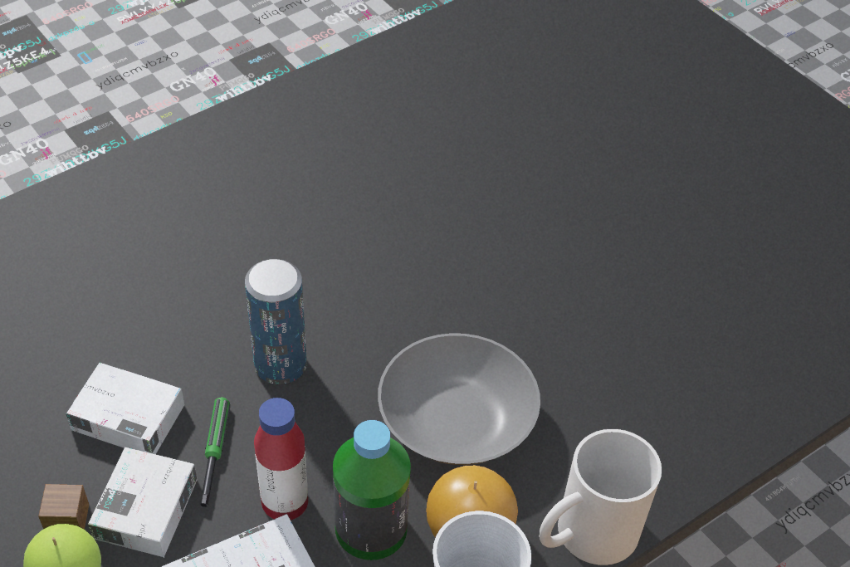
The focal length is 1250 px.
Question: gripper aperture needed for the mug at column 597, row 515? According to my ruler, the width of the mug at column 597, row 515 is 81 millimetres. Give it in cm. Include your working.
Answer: Physical size = 8.1 cm (your figure)
No estimate is needed, so the answer is 8.1 cm.
